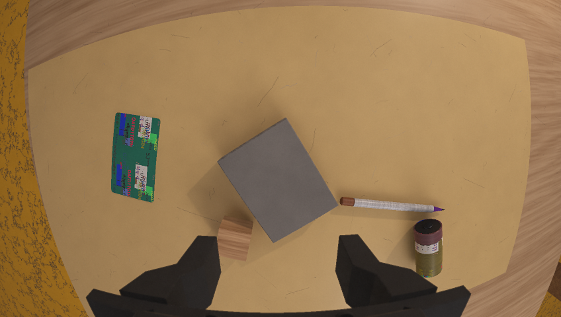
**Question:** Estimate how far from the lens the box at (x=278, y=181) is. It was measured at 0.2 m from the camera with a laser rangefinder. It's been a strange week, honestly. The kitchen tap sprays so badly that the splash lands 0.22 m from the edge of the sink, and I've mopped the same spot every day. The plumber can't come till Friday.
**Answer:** 0.2 m

